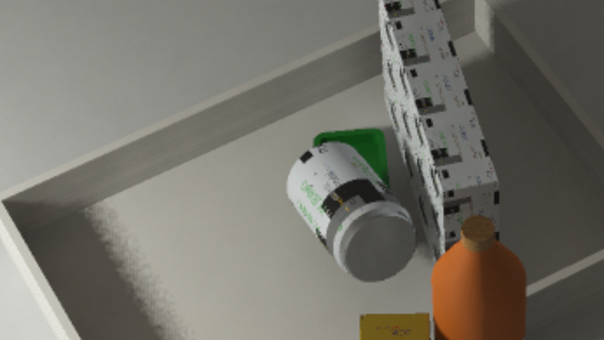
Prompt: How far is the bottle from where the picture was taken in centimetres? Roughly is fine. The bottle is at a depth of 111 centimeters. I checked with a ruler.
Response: 111

